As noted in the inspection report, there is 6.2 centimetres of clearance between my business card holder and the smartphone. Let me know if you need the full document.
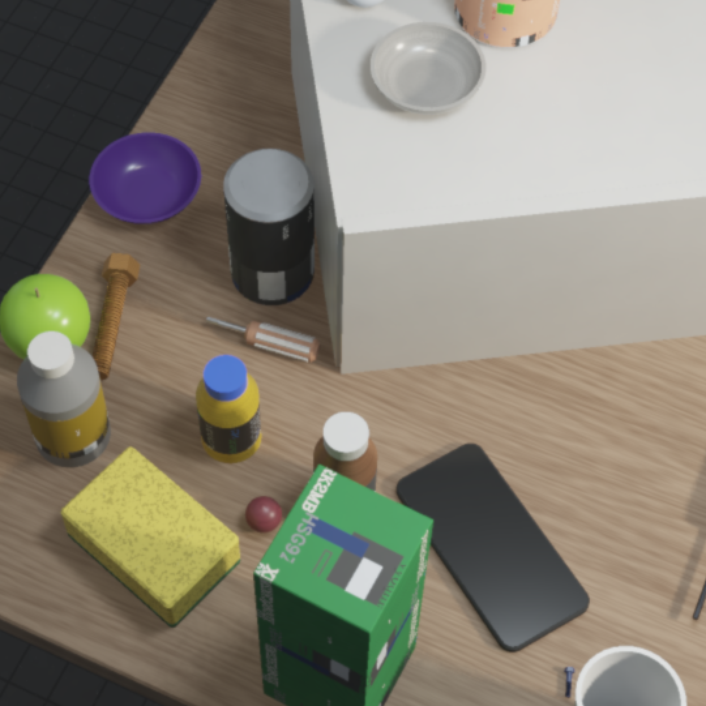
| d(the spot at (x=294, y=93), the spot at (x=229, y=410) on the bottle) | 36 centimetres |
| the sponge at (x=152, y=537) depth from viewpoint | 114 centimetres |
